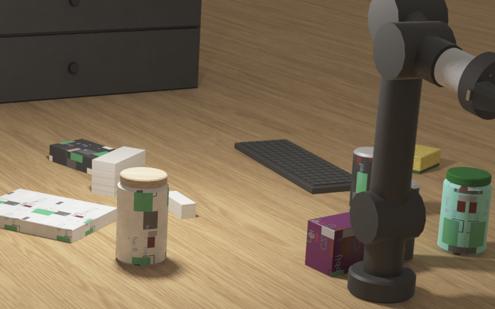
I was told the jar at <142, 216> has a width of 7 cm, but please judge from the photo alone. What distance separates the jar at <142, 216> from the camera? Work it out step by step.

Real span: about 8.0 cm
Edges: (116, 216), (167, 218)
Span in pixels = sqrt((167 - 116)^2 + (218 - 216)^2) = 51 px
Focal length: about 1210 px
Distance from the camera = focal length * real span / span in pixels = 1210 * 8.0 / 51 = 189.8 cm
